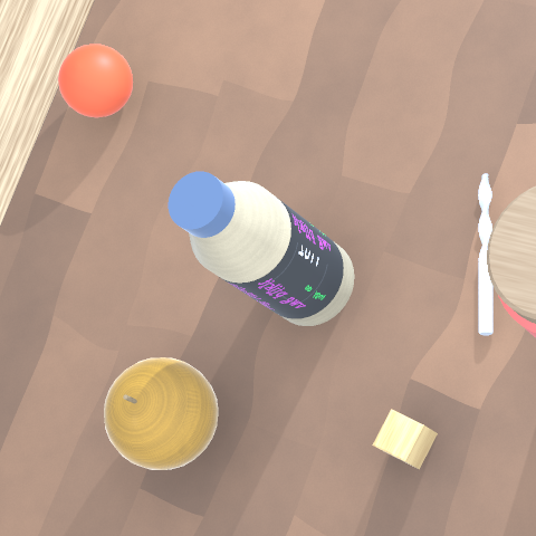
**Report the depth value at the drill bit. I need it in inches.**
The z-distance from the camera to the drill bit is 38.6 inches.

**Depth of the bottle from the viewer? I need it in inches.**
In camera coordinates, the bottle has a depth of 36.3 inches.

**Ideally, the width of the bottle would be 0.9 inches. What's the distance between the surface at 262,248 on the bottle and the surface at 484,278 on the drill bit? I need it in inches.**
The surface at 262,248 on the bottle and the surface at 484,278 on the drill bit are 4.9 inches apart.

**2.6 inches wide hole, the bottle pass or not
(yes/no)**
yes

